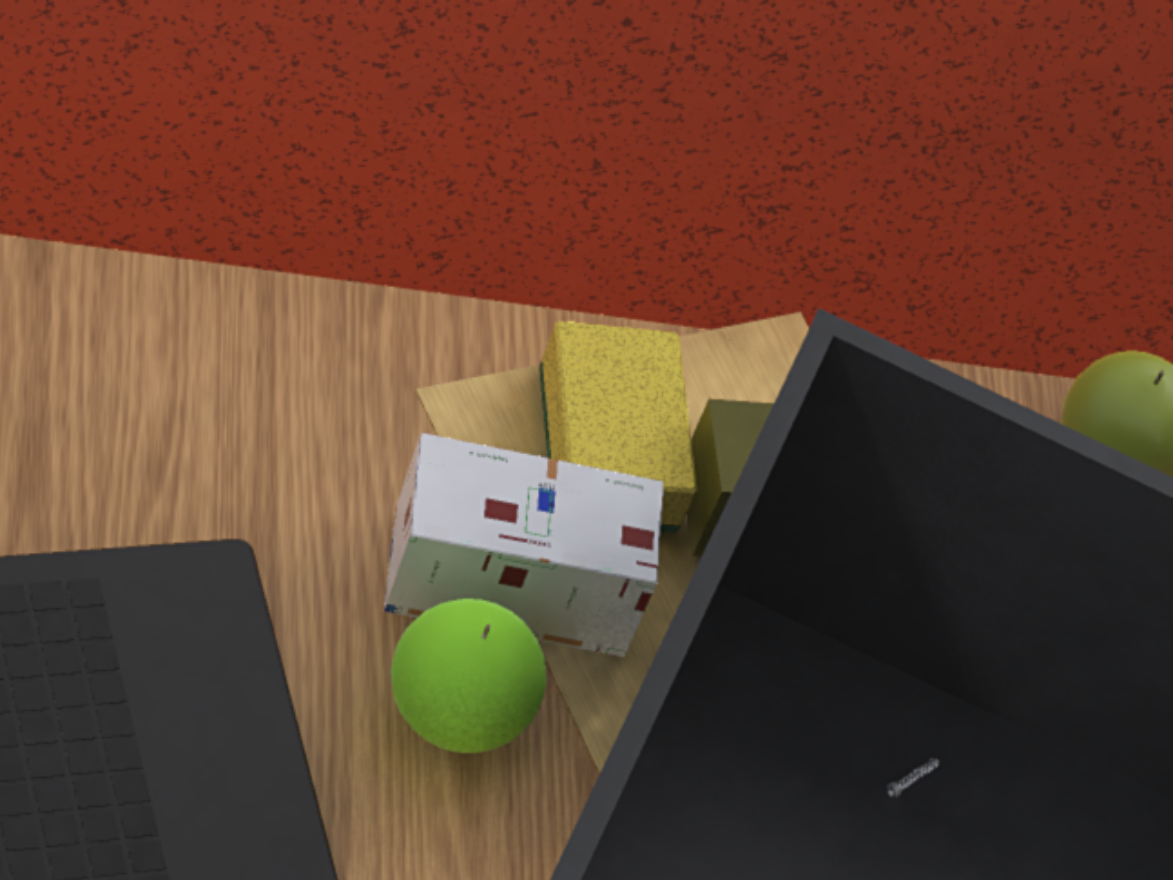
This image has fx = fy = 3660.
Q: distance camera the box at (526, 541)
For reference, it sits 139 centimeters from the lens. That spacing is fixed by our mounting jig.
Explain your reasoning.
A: Depth = 139.0 cm (given)
So the depth is 139.0 cm.
